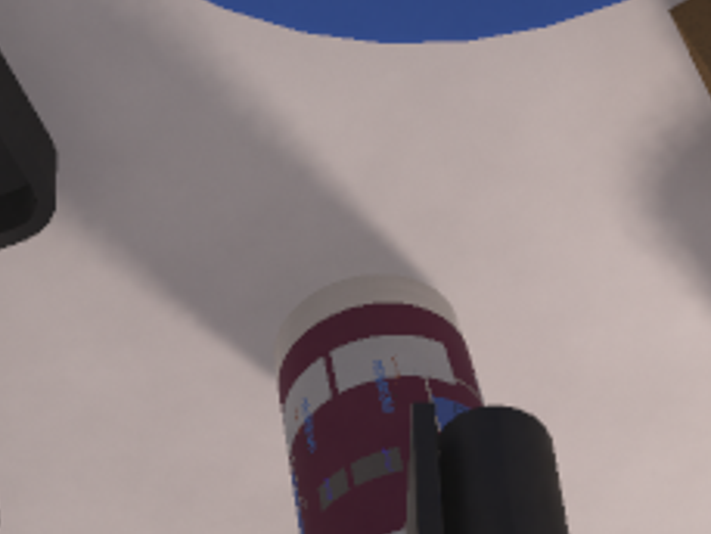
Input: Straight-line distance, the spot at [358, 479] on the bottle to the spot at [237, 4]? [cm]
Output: 14.1
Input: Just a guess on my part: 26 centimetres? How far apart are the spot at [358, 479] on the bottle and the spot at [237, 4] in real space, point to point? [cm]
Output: 14.1
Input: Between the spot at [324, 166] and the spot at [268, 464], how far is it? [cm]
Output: 13.8
